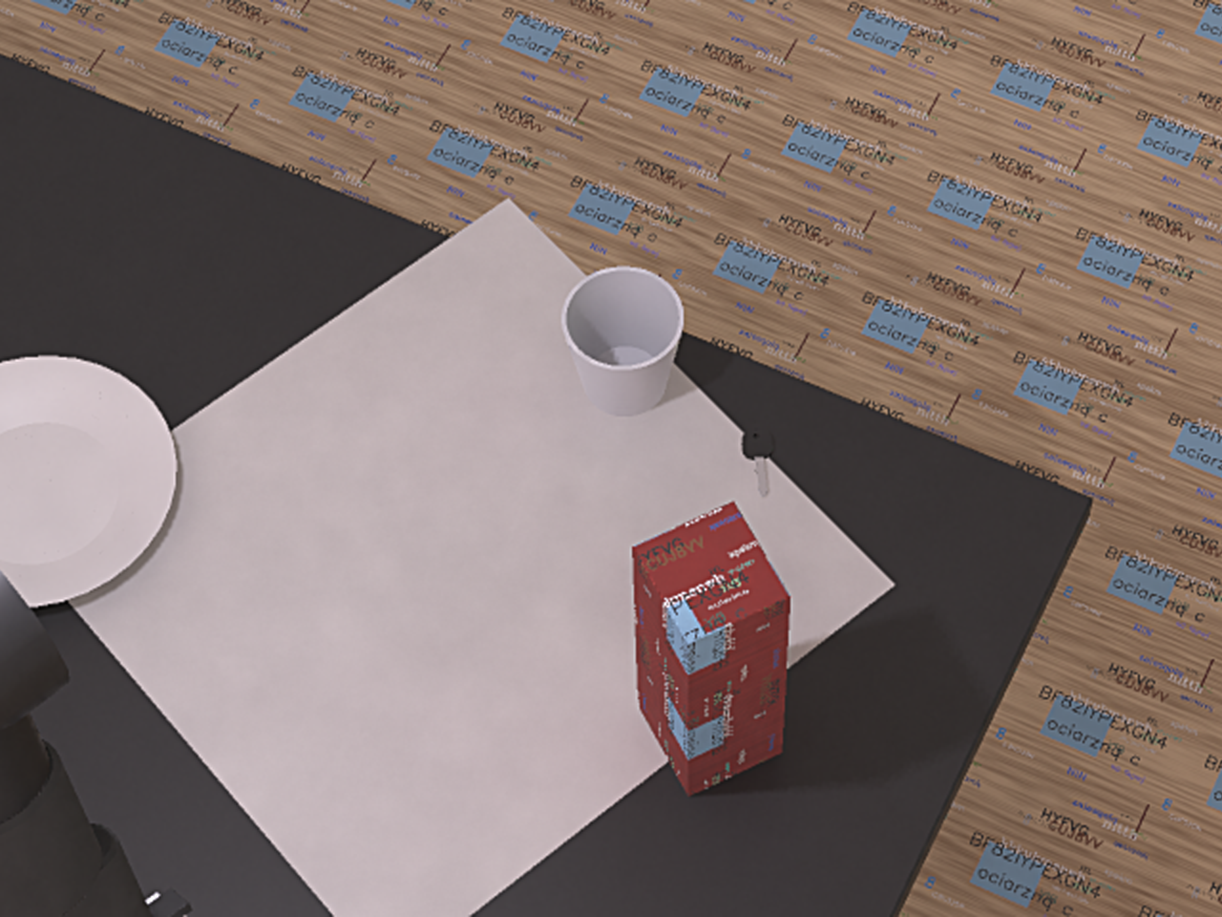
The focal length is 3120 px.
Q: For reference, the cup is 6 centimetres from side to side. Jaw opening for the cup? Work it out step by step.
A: True size ≈ 6.0 cm (as stated)
There's nothing to calculate: the width is 6.0 cm.
